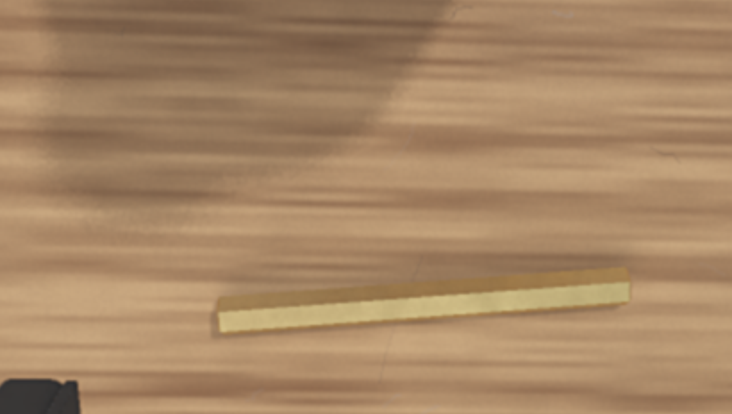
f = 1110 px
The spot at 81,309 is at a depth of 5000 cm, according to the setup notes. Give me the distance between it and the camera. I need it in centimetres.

Roughly 22.3 cm. The 5000 cm figure must have the wrong number or unit.

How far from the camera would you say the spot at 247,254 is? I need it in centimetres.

around 22 cm

